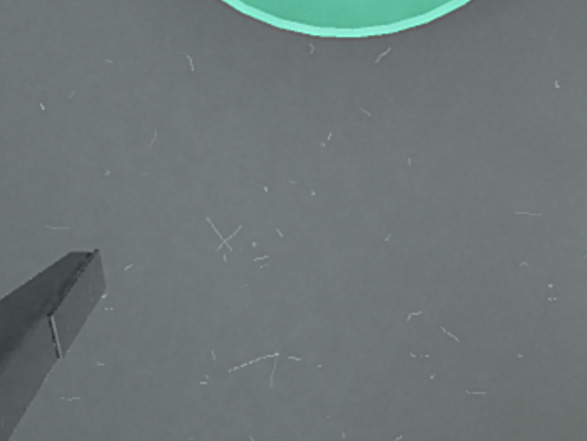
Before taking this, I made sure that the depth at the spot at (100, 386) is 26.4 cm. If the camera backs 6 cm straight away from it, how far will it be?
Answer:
32.4 cm.
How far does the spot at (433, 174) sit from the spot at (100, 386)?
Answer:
15.9 cm.
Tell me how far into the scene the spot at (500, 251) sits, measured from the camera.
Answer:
21.2 cm.
